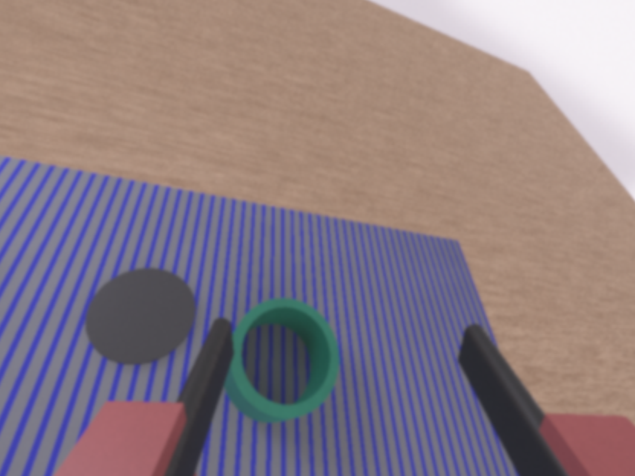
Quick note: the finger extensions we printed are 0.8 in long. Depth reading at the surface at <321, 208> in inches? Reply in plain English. About 63.9 in from the camera.
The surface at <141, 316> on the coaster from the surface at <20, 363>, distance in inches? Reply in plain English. Estimated: 3.2 in.
